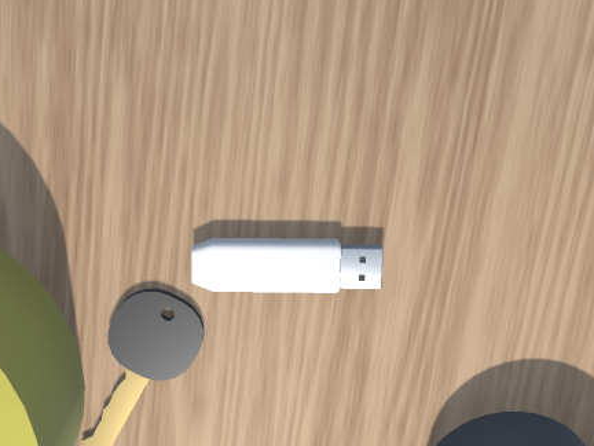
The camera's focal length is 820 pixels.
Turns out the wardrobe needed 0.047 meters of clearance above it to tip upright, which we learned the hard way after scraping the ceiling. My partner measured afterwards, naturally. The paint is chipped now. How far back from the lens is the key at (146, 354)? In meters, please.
0.24 meters
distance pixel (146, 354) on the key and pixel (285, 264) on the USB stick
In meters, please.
0.05 meters
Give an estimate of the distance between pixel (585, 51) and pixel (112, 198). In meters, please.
0.14 meters
